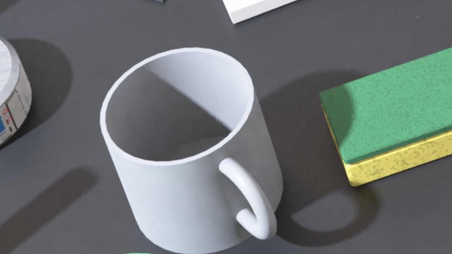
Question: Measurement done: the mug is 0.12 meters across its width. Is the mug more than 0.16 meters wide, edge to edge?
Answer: no

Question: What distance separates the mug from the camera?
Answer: 2.21 meters

